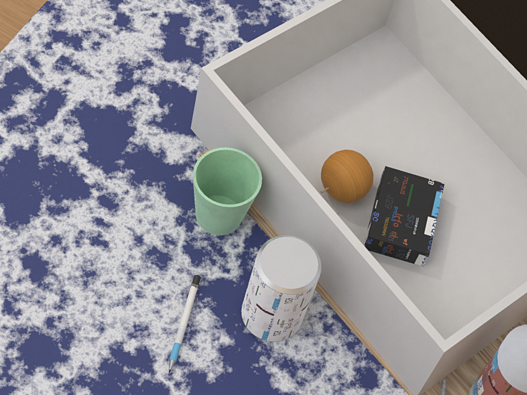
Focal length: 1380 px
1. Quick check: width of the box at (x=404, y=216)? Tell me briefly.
Around 0.07 metres, I'd say.
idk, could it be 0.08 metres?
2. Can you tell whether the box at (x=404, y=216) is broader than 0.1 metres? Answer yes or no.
No.
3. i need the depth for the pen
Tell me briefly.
1.44 metres.
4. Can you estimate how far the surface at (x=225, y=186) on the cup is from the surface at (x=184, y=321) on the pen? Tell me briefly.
Close to 0.17 metres.
